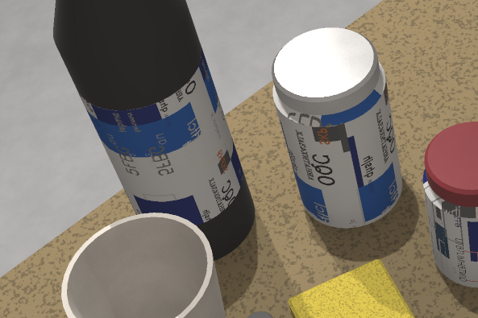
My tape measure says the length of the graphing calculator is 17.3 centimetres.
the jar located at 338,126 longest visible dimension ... 13.4 centimetres
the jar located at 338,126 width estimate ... 6.7 centimetres
